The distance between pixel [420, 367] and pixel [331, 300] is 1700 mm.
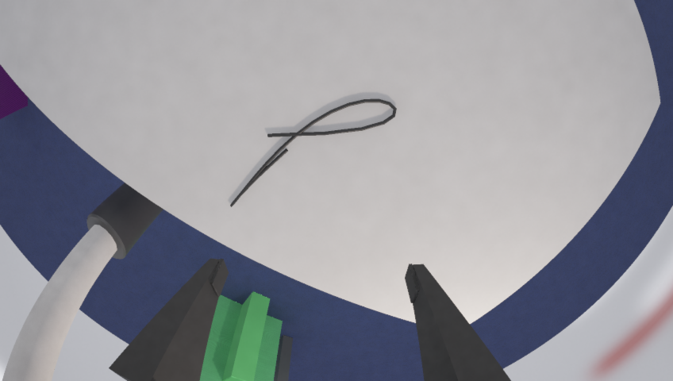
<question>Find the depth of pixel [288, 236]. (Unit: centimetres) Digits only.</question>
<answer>26.8</answer>
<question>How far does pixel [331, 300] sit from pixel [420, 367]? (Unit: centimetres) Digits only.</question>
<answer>170</answer>
